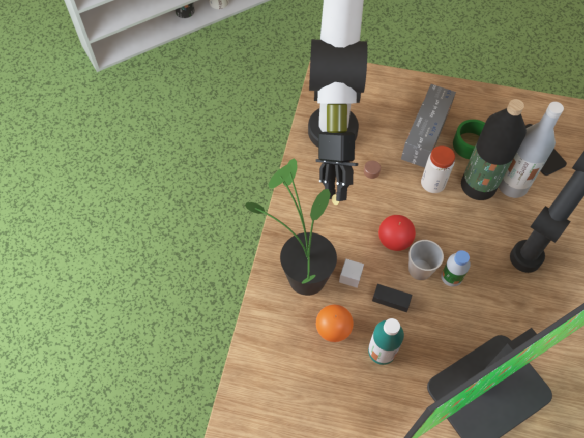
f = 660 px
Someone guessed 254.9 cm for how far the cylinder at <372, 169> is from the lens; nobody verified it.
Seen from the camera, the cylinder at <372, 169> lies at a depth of 163 cm.
